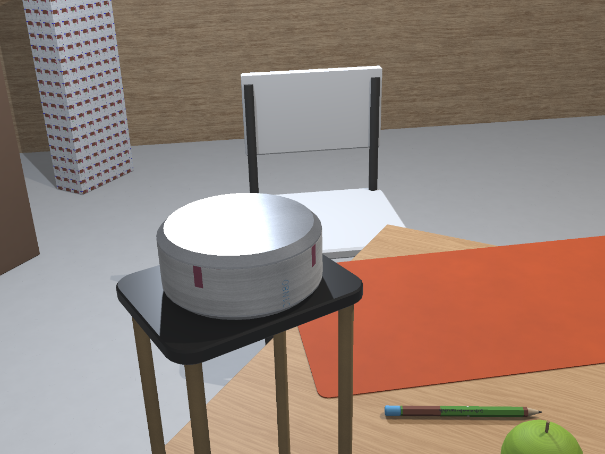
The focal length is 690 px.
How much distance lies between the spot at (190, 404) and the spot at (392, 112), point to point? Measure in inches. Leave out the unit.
161.4

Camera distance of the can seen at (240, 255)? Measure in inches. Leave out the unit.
12.6

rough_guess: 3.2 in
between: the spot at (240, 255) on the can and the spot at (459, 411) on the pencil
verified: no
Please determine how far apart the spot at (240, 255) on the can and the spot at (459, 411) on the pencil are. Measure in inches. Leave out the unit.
16

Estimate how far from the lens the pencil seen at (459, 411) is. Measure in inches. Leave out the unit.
25.6

